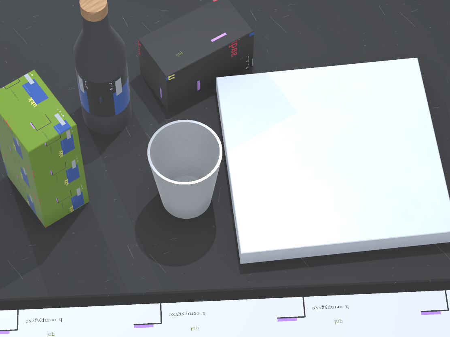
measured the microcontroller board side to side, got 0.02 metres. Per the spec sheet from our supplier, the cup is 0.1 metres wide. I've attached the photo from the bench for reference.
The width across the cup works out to 0.1 metres.
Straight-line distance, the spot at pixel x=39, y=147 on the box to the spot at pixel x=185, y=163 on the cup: 0.27 metres.
